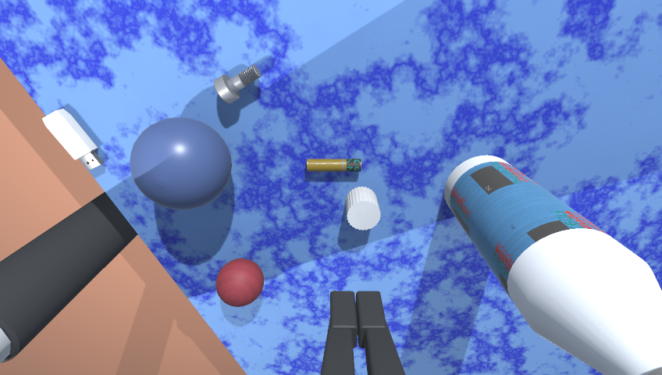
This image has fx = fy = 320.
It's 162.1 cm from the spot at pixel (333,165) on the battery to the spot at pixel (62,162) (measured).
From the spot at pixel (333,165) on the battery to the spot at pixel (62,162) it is 162.1 cm.
